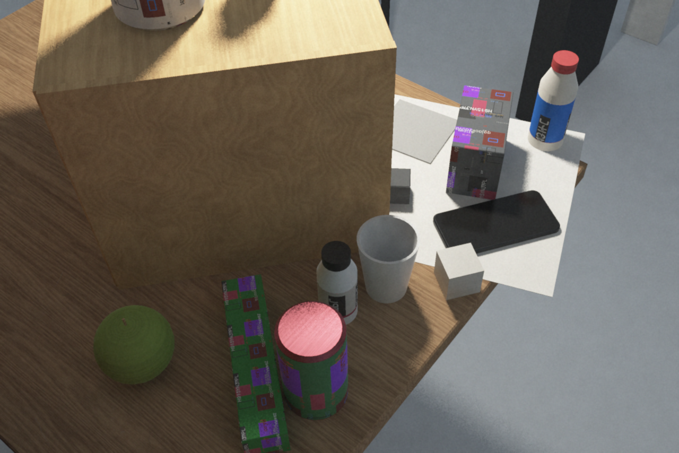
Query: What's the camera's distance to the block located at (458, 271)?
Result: approx. 82 centimeters
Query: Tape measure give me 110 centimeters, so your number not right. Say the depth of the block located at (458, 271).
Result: 110 centimeters
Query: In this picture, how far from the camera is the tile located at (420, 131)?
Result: approx. 137 centimeters
